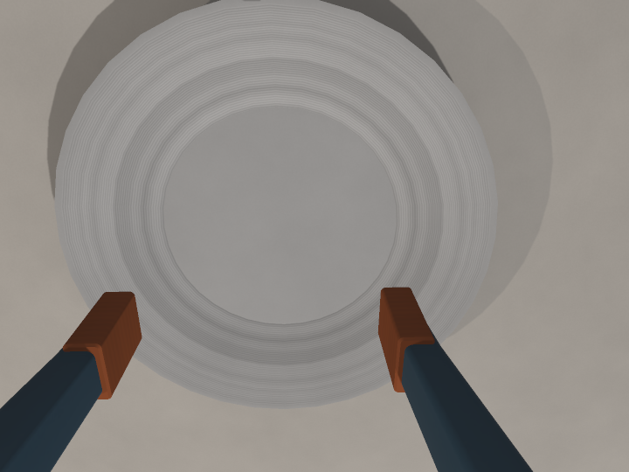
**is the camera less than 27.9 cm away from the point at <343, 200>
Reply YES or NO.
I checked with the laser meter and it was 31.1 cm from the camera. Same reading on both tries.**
NO

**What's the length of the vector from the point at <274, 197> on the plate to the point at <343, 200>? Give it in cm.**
4.7 cm

